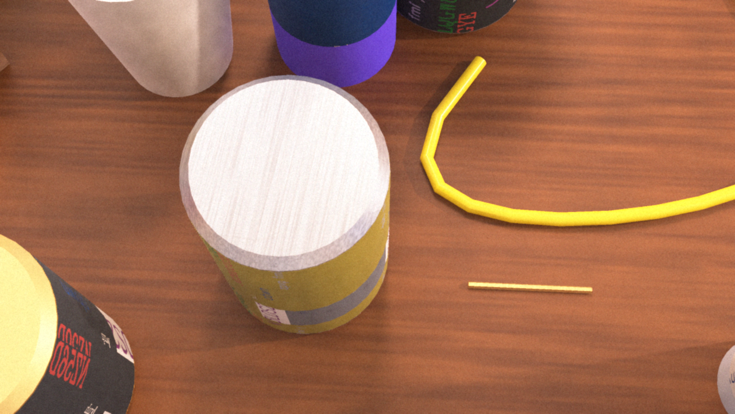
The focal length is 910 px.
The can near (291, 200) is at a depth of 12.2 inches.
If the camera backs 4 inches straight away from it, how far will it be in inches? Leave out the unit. 16.2
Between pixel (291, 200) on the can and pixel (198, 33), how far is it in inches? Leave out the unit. 4.7
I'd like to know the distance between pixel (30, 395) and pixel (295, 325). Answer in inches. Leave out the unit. 4.8
